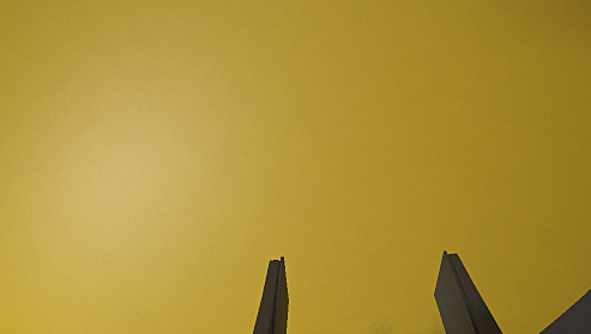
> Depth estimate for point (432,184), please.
20.8 cm
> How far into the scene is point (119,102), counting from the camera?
19.5 cm
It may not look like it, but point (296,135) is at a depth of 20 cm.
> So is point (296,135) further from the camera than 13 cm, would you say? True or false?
true
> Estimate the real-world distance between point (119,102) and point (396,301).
22 cm
